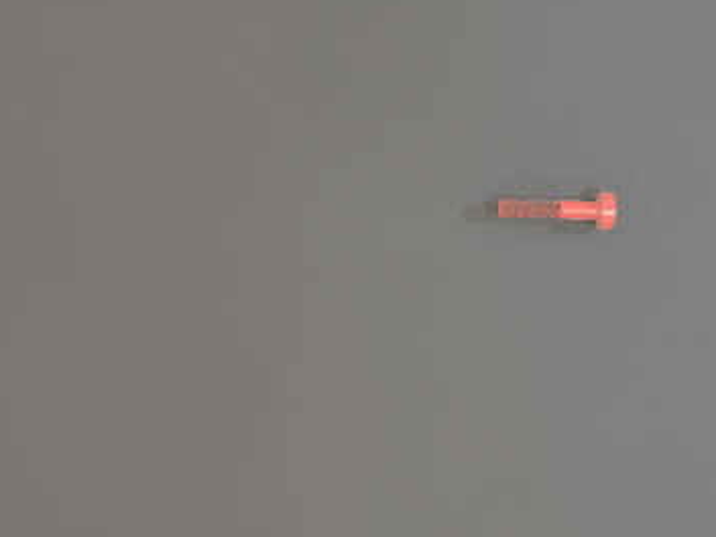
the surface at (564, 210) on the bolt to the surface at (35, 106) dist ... 16.3 centimeters.
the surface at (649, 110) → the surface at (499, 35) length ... 5.4 centimeters.
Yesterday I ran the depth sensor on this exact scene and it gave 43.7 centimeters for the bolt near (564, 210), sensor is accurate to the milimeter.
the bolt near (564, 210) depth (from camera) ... 43.7 centimeters.
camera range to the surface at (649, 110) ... 44.8 centimeters.
